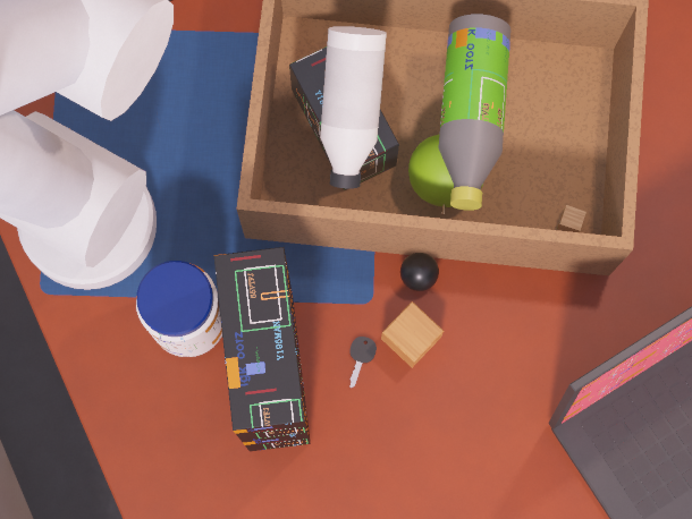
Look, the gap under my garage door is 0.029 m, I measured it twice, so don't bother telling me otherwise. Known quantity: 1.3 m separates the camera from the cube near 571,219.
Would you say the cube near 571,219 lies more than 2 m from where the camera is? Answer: no
